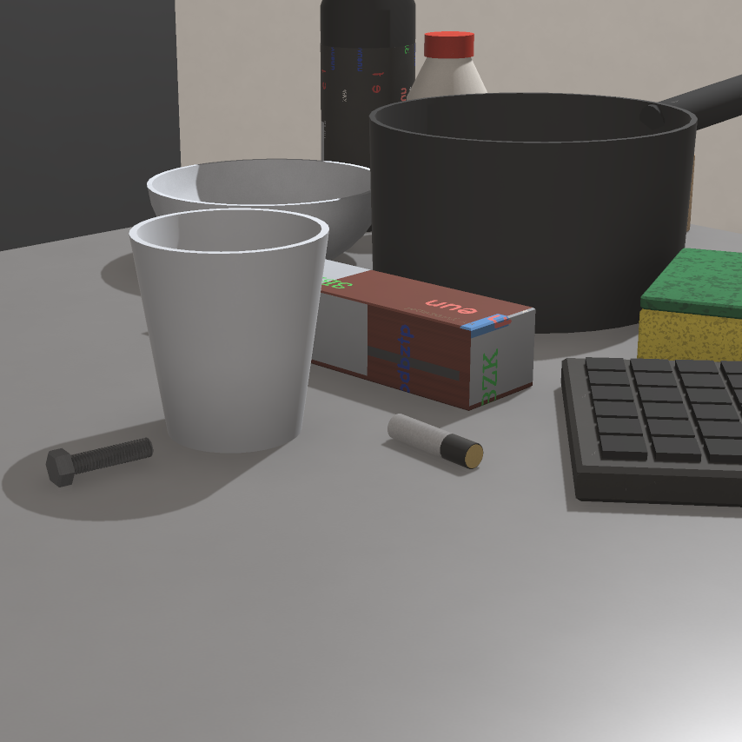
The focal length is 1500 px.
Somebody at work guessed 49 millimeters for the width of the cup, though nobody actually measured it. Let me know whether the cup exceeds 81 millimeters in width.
no
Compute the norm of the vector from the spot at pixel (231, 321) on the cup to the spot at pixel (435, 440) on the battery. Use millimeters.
92
